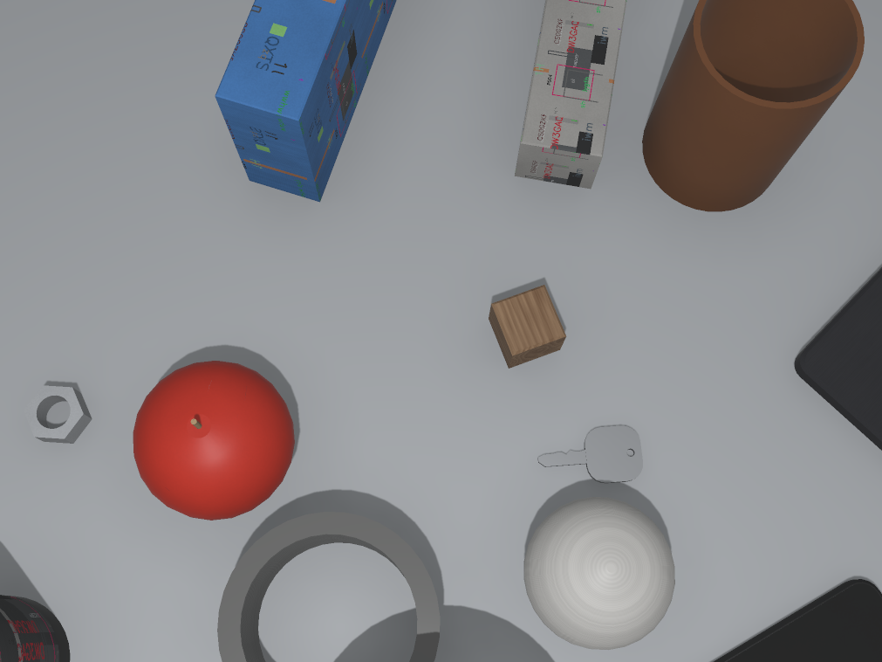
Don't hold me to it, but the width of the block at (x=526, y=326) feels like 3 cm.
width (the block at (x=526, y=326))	3.1 cm
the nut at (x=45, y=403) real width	2.9 cm
